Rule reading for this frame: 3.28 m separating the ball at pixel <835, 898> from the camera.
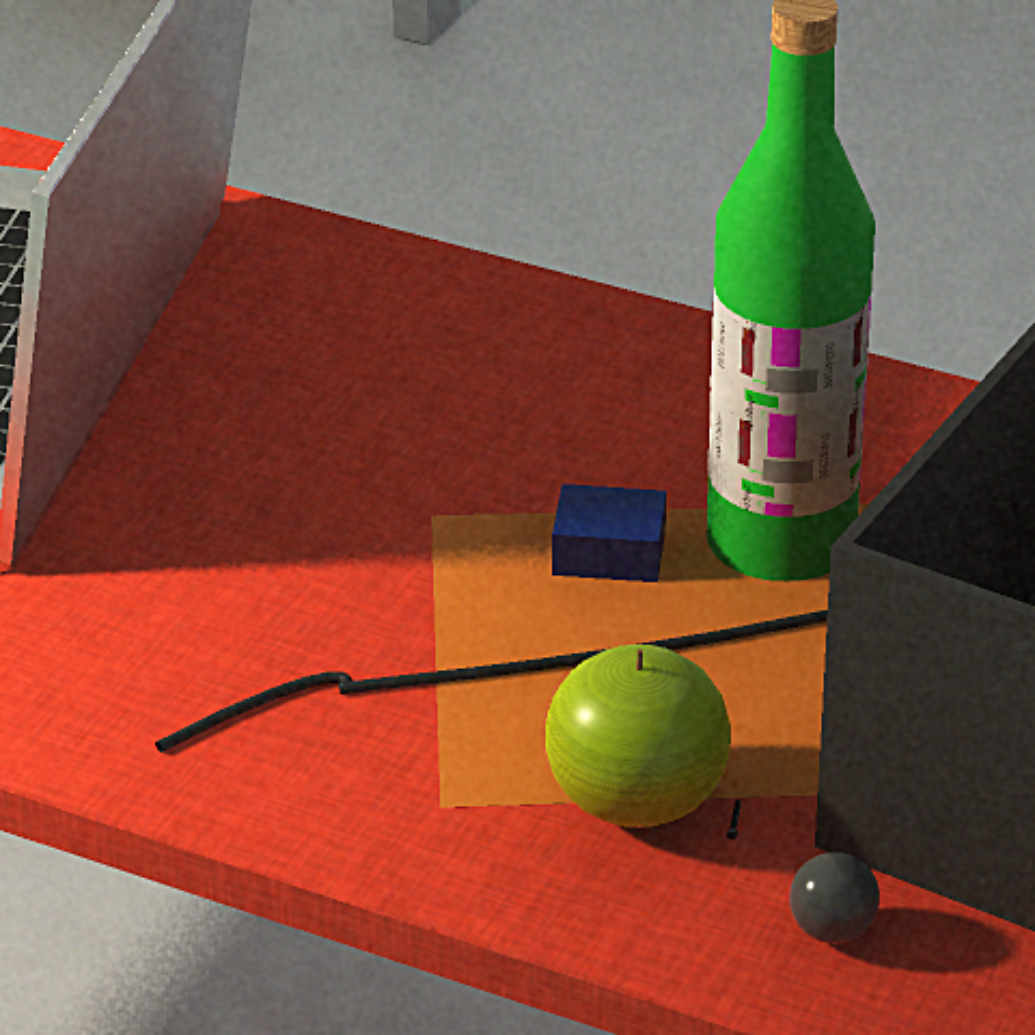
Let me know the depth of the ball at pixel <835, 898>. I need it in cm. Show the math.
Depth ≈ 328.0 cm (given)
Answer: 328.0 cm
